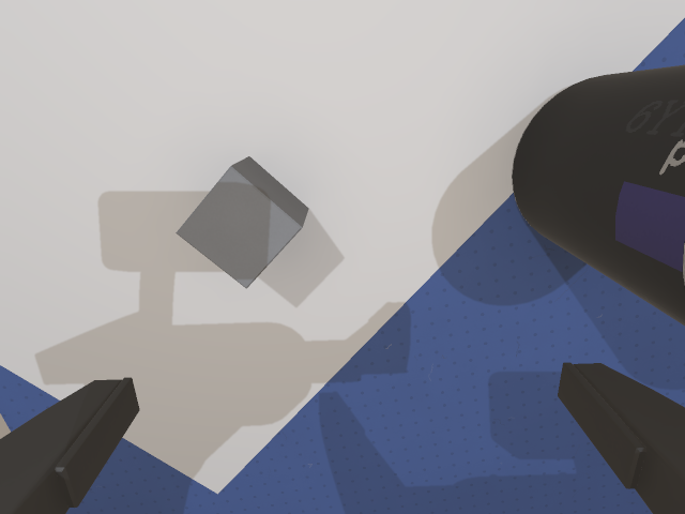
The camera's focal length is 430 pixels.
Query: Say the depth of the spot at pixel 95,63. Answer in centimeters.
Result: ~17.8 cm.
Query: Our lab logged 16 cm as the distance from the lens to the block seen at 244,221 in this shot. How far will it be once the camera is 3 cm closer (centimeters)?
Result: 13 cm.
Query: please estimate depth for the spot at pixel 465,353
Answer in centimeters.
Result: ~21.9 cm.
